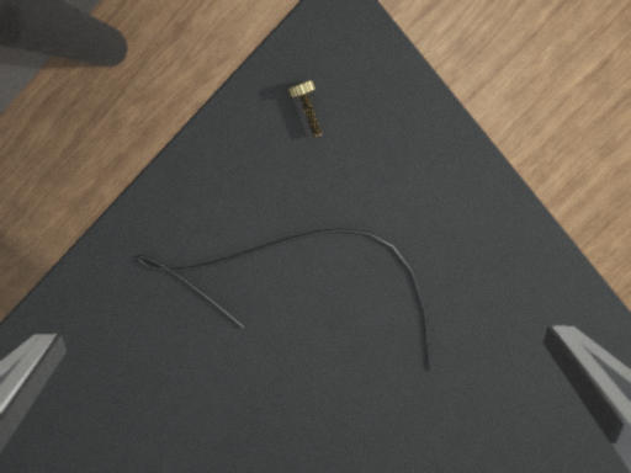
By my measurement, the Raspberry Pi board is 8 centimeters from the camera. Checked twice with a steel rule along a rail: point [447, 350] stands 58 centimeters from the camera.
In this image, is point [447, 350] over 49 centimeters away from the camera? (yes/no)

Yes

